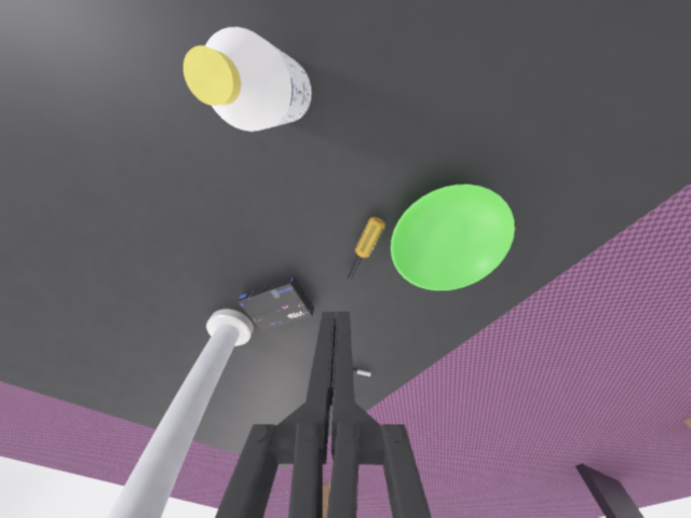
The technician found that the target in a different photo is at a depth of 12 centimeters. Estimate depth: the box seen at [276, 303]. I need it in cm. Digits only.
46.7

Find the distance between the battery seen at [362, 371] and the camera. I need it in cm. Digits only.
59.3

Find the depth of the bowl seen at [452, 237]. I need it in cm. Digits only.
40.8

